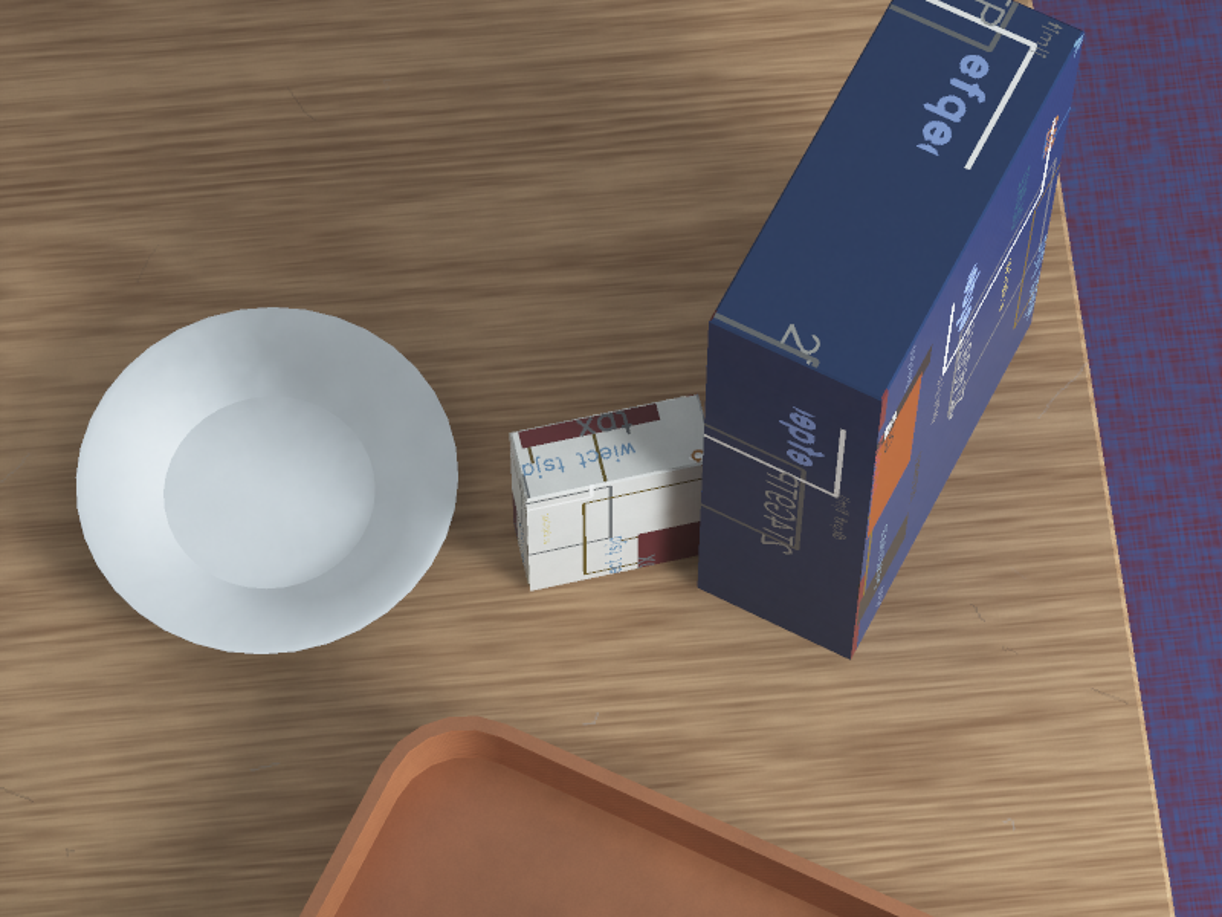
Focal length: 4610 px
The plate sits 5.6 ft from the camera.
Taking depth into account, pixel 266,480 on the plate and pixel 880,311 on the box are 1 ft apart.
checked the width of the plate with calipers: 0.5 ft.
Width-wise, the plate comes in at 0.5 ft.
